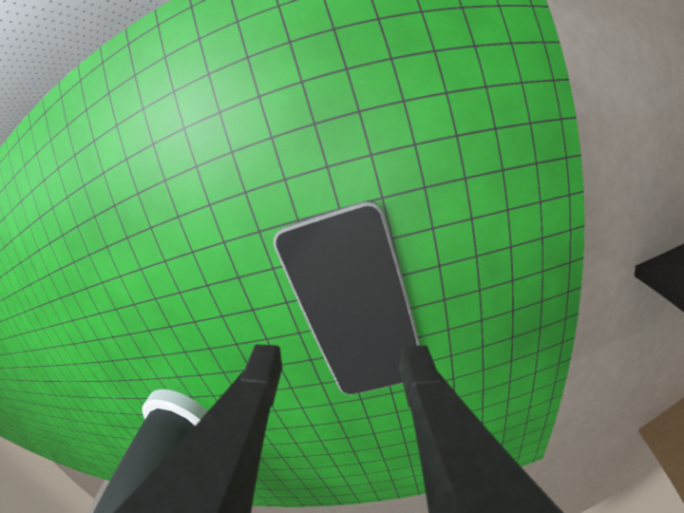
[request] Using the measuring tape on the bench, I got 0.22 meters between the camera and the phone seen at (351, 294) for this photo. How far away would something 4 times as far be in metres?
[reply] 0.88 meters.
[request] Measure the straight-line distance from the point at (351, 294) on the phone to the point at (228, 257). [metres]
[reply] Approx. 0.09 meters.
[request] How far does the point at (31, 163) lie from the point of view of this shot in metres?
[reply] Approx. 0.19 meters.
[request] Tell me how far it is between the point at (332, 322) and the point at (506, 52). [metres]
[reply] Approx. 0.23 meters.
